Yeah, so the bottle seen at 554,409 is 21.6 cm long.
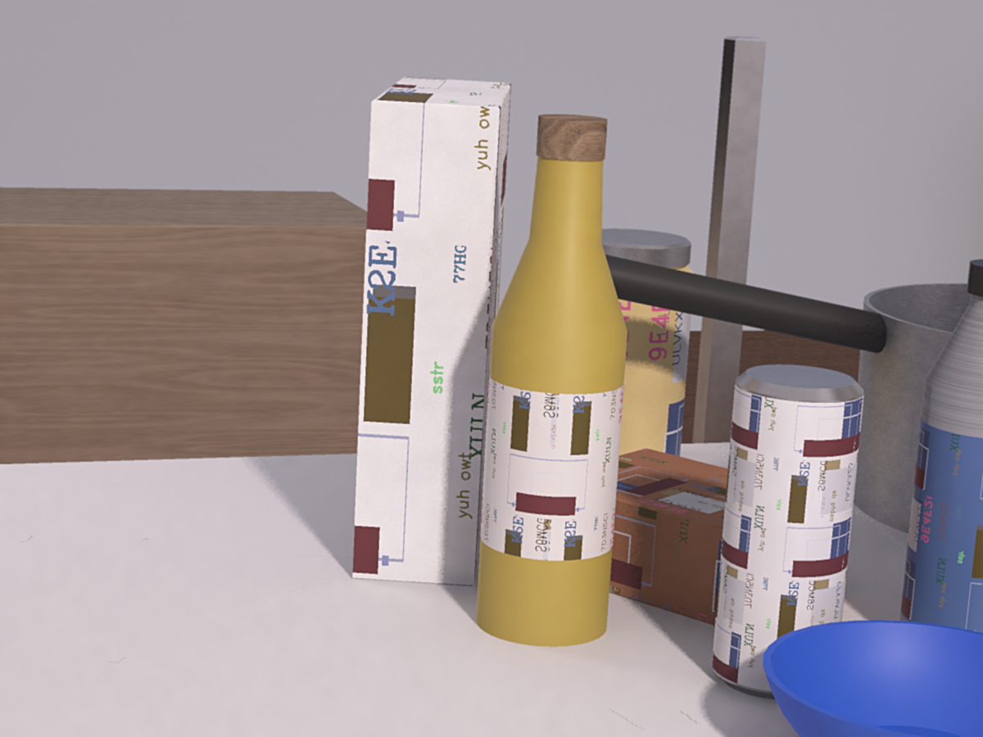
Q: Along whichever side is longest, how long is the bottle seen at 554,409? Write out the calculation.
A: Real span ≈ 21.6 cm (your figure)
There's nothing to calculate: the length is 21.6 cm.
